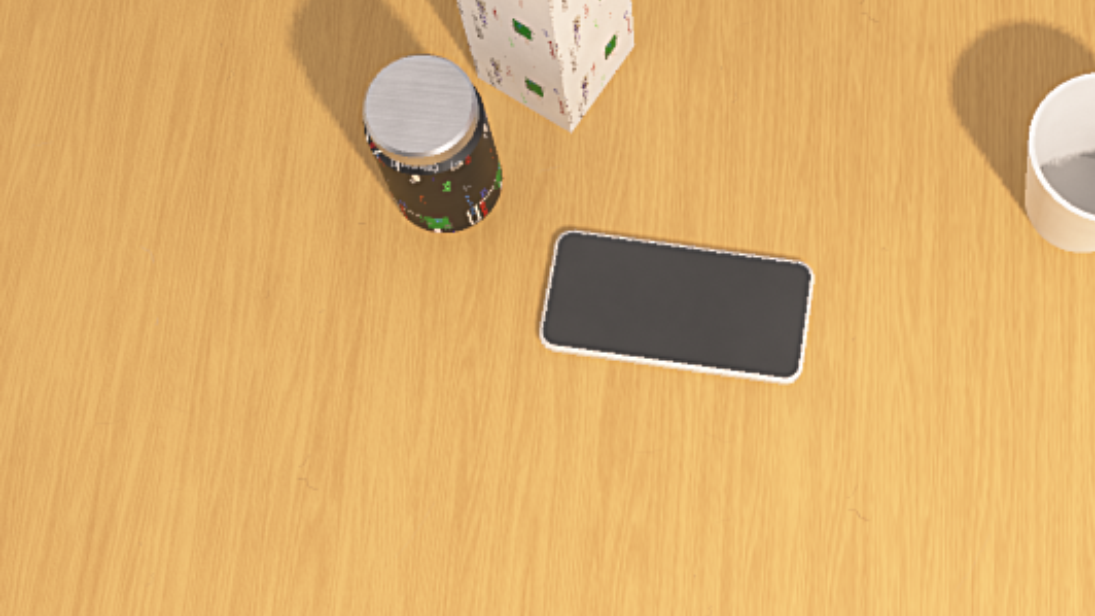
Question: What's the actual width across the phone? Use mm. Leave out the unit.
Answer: 74

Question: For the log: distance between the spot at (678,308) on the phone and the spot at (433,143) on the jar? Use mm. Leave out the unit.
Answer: 175

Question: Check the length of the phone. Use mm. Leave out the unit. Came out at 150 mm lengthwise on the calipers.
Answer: 150

